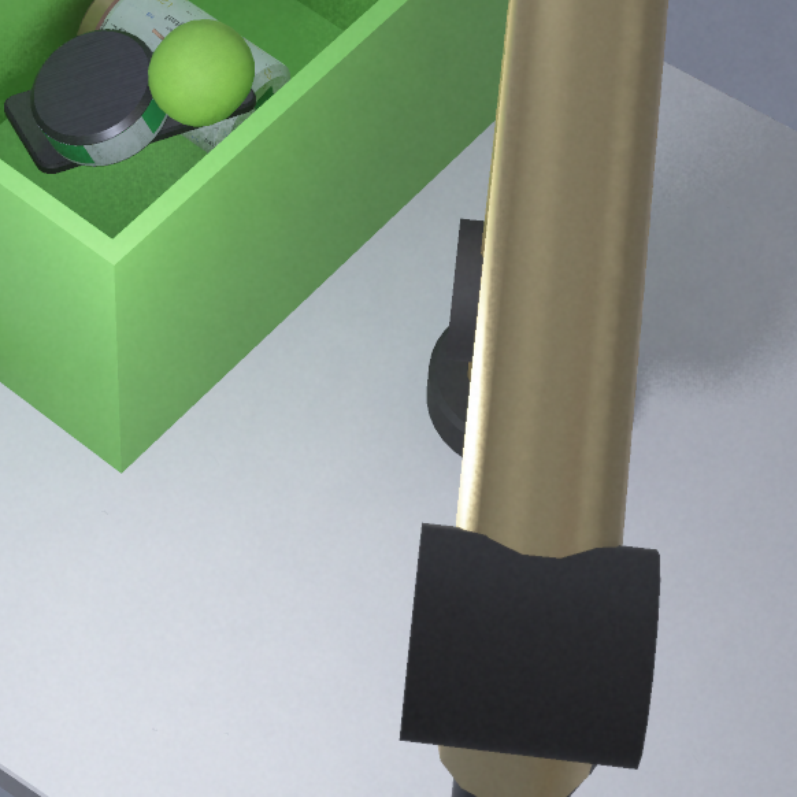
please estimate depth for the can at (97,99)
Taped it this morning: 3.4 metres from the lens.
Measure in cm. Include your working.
Distance from the camera = 340.0 cm (as stated)
There's nothing to calculate: the depth is 340.0 cm.
